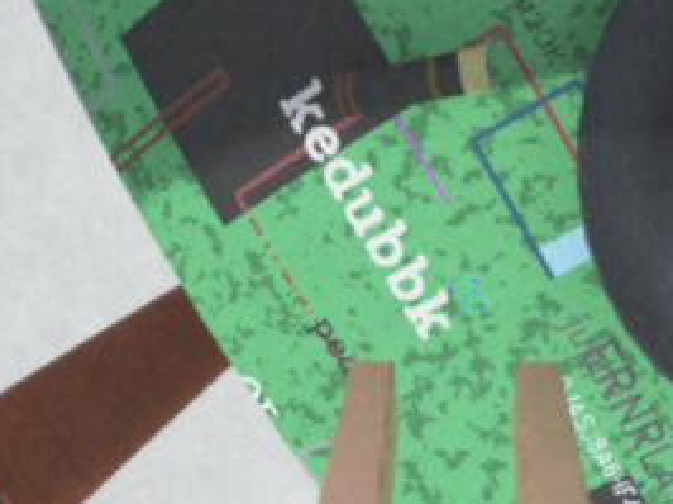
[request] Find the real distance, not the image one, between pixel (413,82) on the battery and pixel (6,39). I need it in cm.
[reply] about 111.4 cm
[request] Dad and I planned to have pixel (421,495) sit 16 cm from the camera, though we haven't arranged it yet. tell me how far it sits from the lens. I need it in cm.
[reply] about 25.3 cm
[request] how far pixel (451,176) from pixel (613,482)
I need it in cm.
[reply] about 13.1 cm
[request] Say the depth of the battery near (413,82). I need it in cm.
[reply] about 19.8 cm
